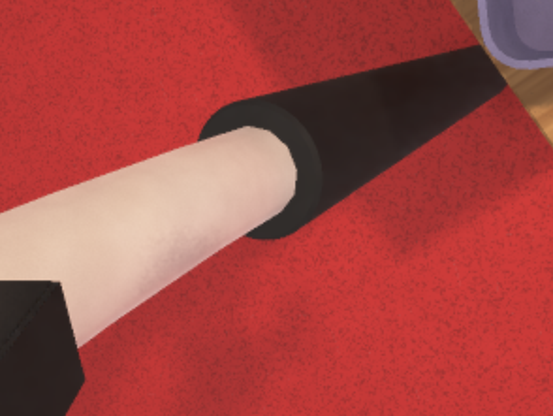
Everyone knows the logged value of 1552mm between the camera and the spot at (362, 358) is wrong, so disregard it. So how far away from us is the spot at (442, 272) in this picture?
around 1191mm
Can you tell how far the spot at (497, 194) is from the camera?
around 1106mm
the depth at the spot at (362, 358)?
around 1319mm
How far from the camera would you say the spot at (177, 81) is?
around 1346mm
